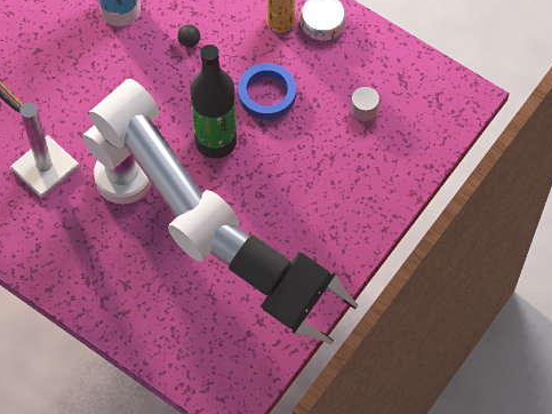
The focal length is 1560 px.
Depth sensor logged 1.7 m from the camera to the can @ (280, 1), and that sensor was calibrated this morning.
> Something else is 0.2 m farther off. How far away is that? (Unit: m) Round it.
1.9 m.
